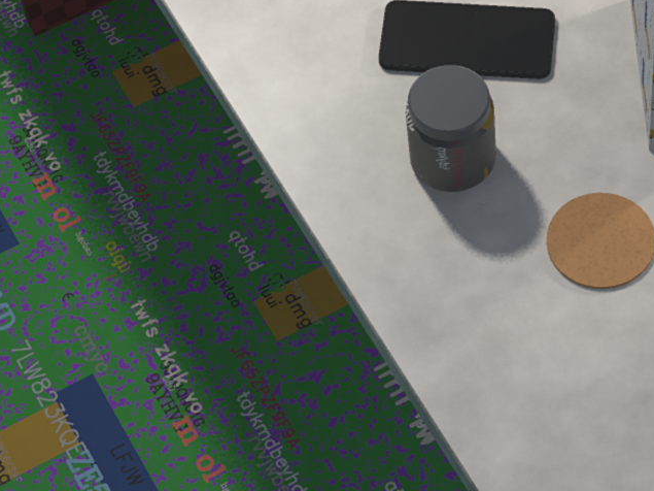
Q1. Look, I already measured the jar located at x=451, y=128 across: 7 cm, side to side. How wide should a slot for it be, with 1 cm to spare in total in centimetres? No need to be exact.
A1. 8 cm

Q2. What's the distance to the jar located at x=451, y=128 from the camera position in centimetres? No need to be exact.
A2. 192 cm

